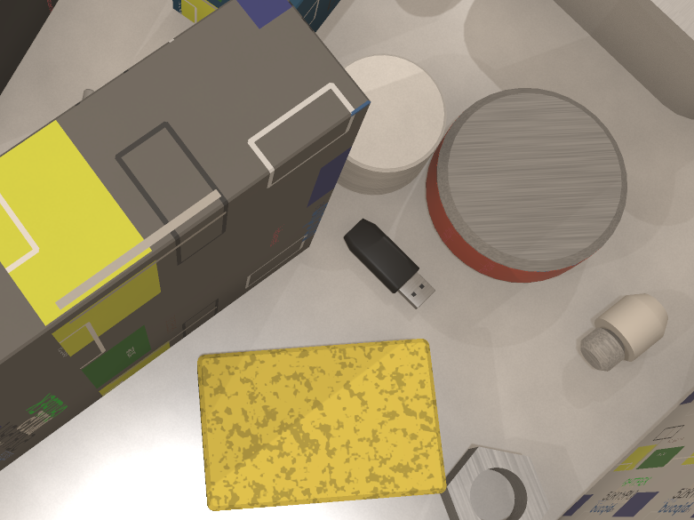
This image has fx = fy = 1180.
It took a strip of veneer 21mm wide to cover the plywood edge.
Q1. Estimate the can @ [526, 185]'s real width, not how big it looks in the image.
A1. 83mm

